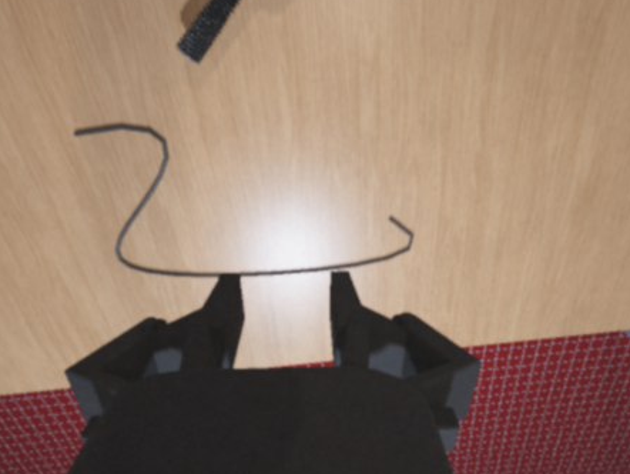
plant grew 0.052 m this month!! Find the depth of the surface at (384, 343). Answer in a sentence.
The surface at (384, 343) sits about 0.109 m away.
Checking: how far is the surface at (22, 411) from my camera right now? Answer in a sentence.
The depth is 1.339 m.
